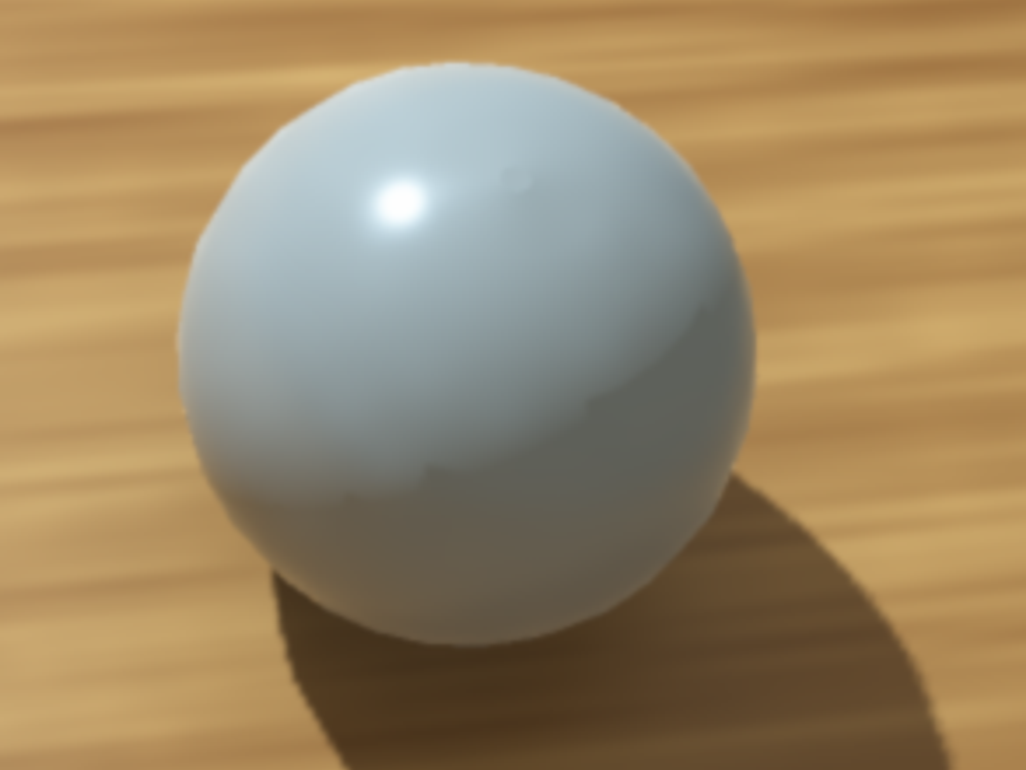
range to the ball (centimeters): 28.1
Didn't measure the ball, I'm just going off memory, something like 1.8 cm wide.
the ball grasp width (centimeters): 4.1
